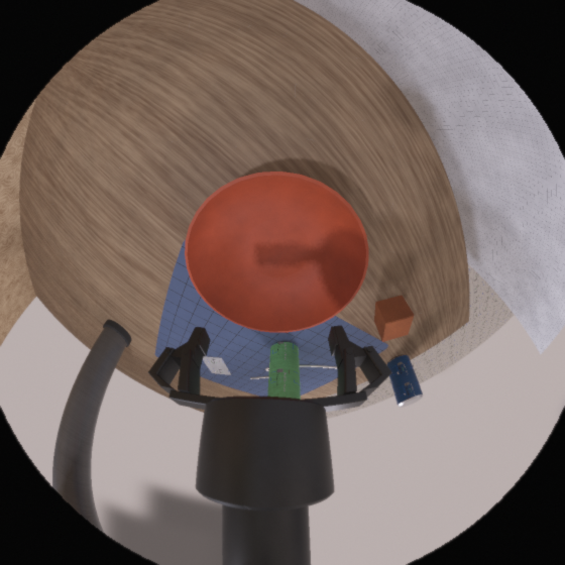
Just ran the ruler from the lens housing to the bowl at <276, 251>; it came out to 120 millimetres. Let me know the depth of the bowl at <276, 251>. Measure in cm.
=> It's 12 cm away.
